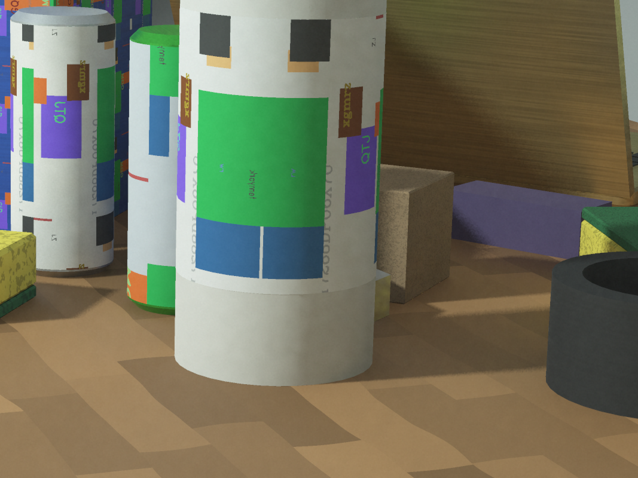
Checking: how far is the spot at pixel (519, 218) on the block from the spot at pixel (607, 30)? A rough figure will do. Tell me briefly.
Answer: Close to 14 cm.
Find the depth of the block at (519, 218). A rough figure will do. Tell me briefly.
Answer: 107 cm from the camera.
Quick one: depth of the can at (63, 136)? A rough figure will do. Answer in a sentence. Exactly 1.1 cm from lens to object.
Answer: About 96 cm, going by the photo. Is 1.1 cm a typo?
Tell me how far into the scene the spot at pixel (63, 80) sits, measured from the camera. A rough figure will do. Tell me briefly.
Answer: Maybe 96 cm.
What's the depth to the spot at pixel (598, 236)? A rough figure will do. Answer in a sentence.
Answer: That's 97 cm.
